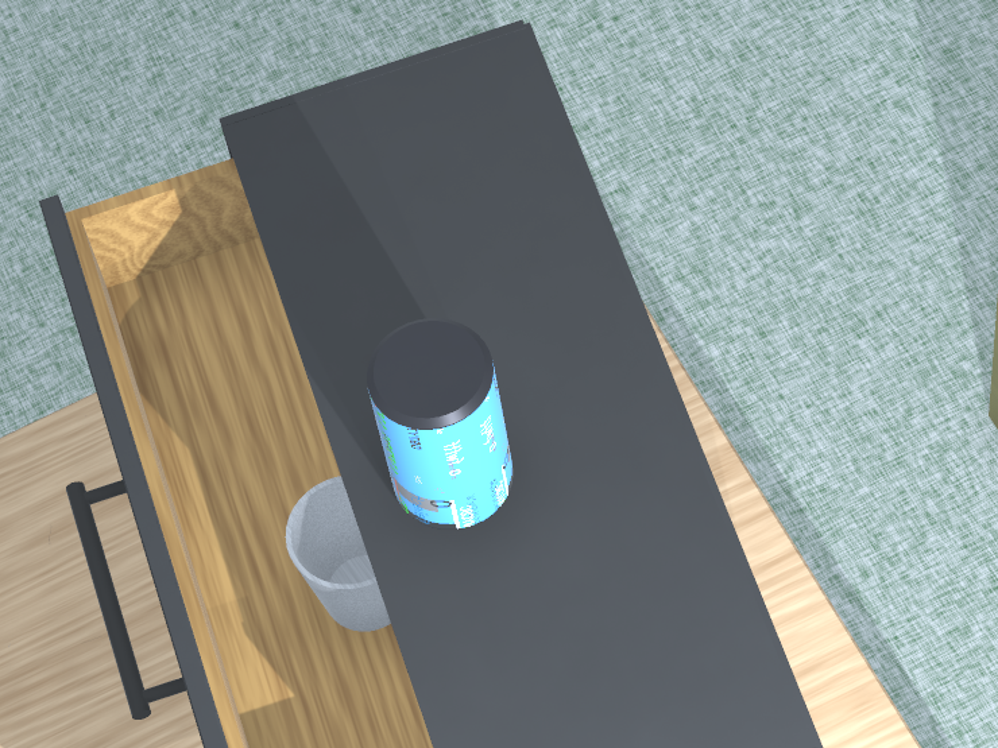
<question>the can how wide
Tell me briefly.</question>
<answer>Roughly 0.06m.</answer>
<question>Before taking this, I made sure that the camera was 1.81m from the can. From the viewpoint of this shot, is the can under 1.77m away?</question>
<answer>no</answer>
